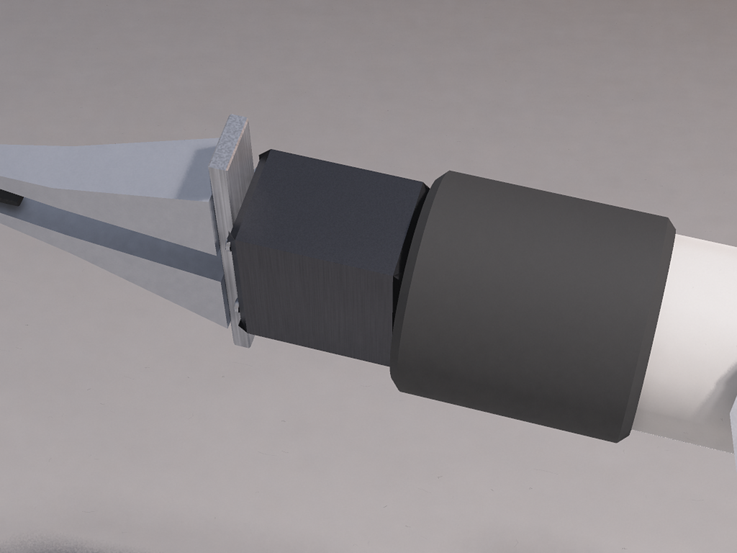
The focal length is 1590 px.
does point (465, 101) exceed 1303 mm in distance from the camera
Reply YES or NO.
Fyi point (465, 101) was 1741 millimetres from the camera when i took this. YES
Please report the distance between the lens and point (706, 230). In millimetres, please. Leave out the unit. 1310
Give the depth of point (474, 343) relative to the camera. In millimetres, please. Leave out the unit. 466
